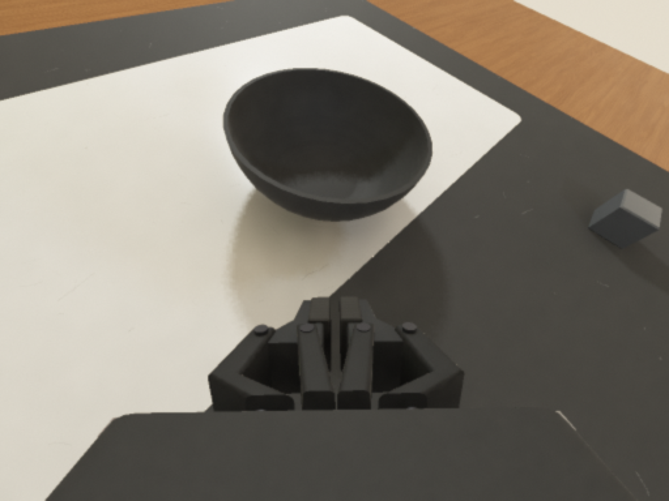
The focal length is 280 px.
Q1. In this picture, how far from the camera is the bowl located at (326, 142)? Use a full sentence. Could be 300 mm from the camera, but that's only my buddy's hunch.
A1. The camera depth at the bowl located at (326, 142) is 238 mm.

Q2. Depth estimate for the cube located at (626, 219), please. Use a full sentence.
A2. The camera sees the cube located at (626, 219) at a depth of 221 mm.

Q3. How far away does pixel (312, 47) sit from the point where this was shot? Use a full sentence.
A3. Along the camera's viewing axis, pixel (312, 47) is 335 mm out.

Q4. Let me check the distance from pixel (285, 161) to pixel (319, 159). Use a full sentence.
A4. Taking depth into account, pixel (285, 161) and pixel (319, 159) are 28 mm apart.

